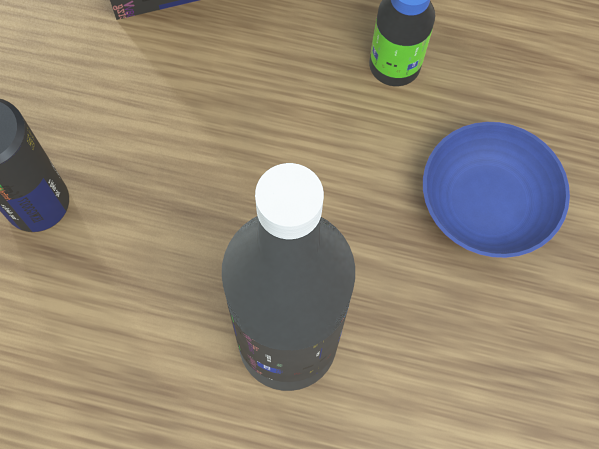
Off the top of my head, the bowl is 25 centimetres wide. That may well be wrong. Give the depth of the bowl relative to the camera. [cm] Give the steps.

Physical size ≈ 11.5 cm
Opposite edges: (427, 163), (566, 216)
Size in the image = √((566 − 427)² + (216 − 163)²) = 149 px
Focal length ≈ 850 px
Depth = focal length × physical size ÷ size in the image = 850 × 11.5 ÷ 149 = 65.6 cm
